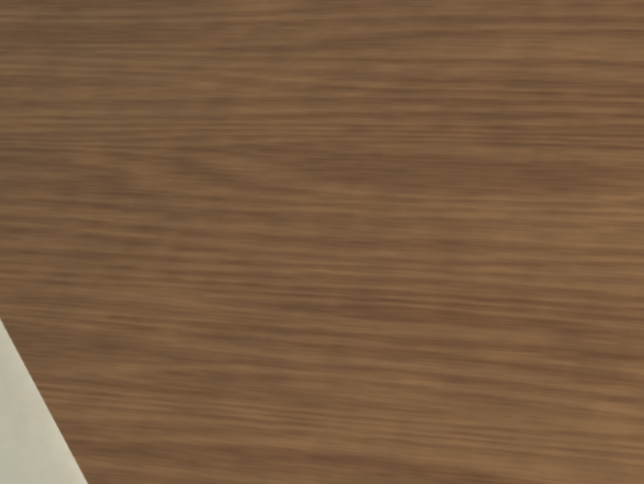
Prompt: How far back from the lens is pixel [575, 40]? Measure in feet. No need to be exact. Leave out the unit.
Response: 7

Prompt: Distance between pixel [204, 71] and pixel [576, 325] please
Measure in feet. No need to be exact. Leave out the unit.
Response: 2

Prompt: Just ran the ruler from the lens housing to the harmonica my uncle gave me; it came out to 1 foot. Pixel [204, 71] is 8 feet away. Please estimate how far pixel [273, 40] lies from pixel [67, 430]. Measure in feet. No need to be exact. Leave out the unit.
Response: 2

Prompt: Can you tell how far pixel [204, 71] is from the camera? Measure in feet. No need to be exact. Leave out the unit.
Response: 8

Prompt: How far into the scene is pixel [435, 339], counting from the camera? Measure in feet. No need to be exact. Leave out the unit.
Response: 7

